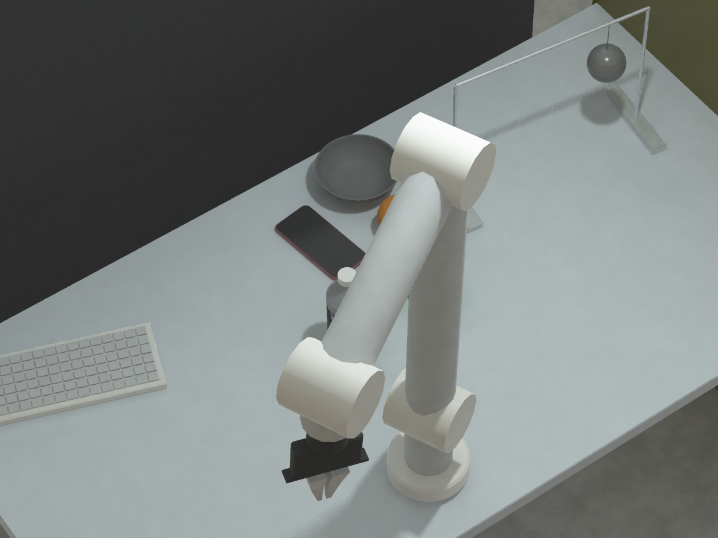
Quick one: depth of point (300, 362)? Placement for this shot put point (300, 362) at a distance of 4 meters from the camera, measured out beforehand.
4 meters
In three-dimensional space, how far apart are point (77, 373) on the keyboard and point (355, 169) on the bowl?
~0.81 meters
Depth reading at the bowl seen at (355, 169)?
~5.32 meters
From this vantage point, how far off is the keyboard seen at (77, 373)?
~4.97 meters
